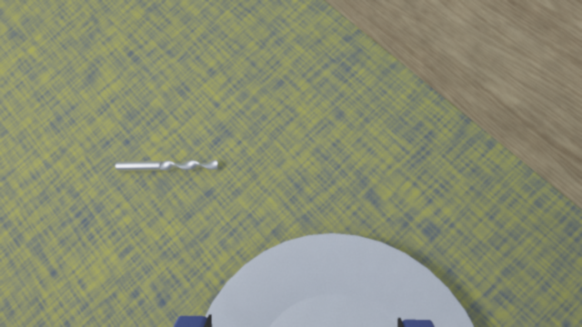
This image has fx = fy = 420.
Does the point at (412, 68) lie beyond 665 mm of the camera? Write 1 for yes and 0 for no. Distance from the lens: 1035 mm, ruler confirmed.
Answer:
1
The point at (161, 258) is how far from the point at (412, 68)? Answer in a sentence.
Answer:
I get 866 mm.
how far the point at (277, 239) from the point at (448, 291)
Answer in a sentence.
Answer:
I get 130 mm.
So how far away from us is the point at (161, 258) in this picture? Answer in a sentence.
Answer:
It's 339 mm away.
